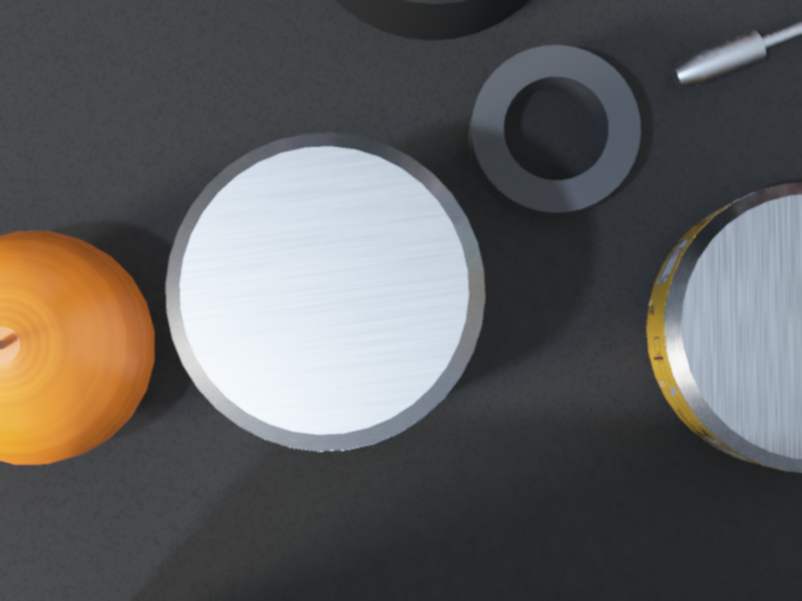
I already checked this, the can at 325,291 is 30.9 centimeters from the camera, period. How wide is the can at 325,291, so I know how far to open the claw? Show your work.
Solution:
Distance ≈ 30.9 cm (as stated)
Edge pixels: (184, 221), (467, 363)
Apparent size = √((467 - 184)² + (363 - 221)²) = 317 px
Focal length ≈ 1250 px
Physical size = distance · apparent size / focal length = 30.9 · 317 / 1250 = 7.8 cm
